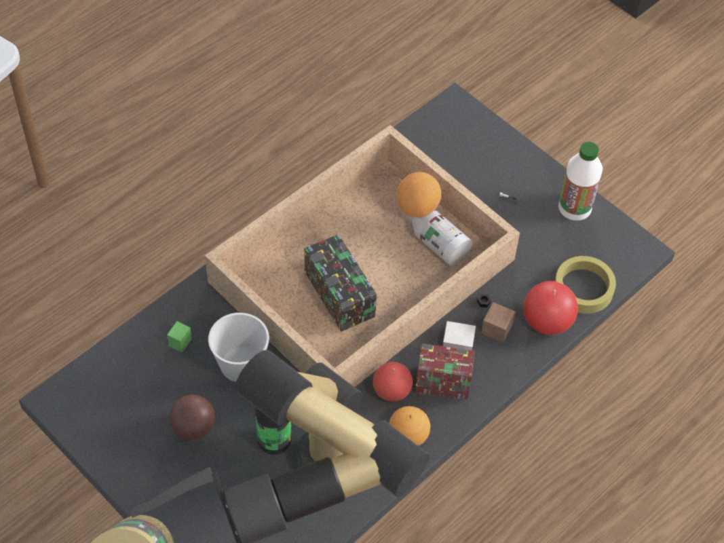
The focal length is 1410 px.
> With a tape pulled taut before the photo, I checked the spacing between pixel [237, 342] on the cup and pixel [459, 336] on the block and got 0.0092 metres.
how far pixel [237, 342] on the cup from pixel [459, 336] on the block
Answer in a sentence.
That 0.0092 metres doesn't fit this picture. I'd estimate 0.35 metres.
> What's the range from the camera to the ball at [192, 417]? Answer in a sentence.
I'd estimate 2.05 metres.
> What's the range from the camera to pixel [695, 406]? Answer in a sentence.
I'd say 3.14 metres.
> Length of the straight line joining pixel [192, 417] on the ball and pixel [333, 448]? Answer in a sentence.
My estimate is 0.22 metres.
